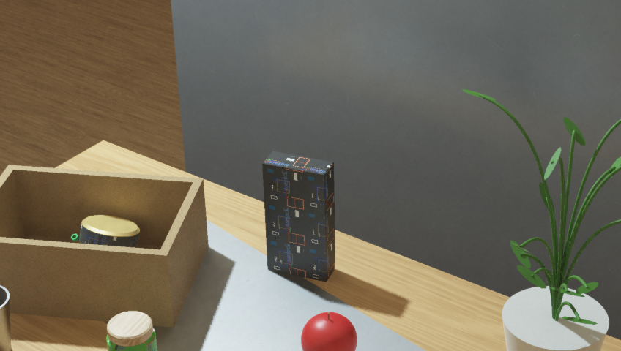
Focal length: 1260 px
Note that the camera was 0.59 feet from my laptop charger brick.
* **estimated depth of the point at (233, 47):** 7.2 feet
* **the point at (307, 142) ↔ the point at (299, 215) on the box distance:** 1.4 feet
